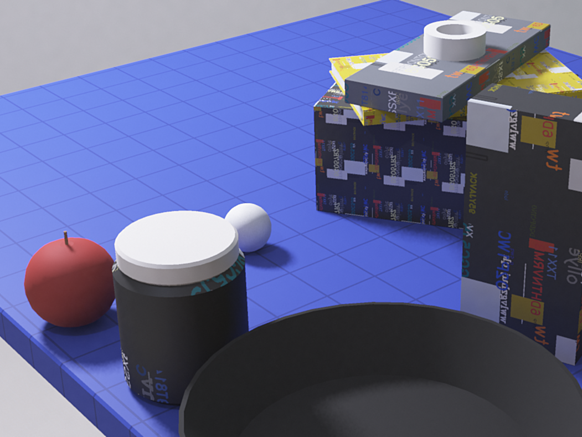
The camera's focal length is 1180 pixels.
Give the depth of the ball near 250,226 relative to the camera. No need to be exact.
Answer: Somewhere near 0.94 metres.
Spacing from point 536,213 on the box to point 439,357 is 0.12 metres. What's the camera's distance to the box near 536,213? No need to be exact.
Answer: 0.8 metres.
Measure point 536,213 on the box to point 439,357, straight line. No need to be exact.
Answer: According to the information above, 0.12 metres.
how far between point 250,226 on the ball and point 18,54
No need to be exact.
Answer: Straight line: 2.74 metres.
